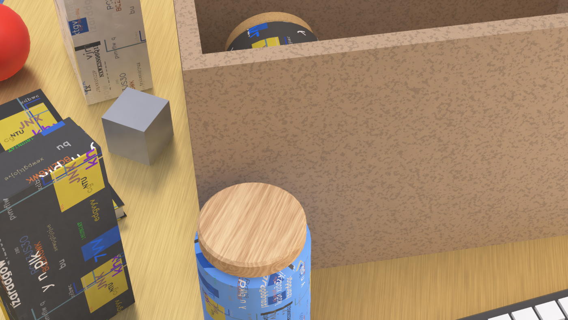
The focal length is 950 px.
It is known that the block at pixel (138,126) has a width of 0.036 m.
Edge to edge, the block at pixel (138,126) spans 0.036 m.
